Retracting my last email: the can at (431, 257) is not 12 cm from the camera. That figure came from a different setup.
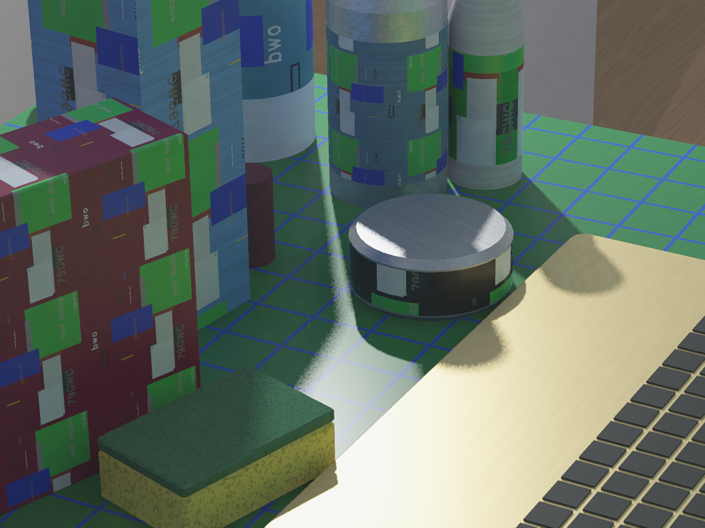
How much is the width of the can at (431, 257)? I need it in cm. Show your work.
Depth ≈ 119.1 cm
Opposite edges: (349, 257), (512, 257)
Apparent size = 512 − 349 = 163 px
Focal length ≈ 2330 px
Physical size = depth × apparent size / focal length = 119.1 × 163 / 2330 = 8.3 cm
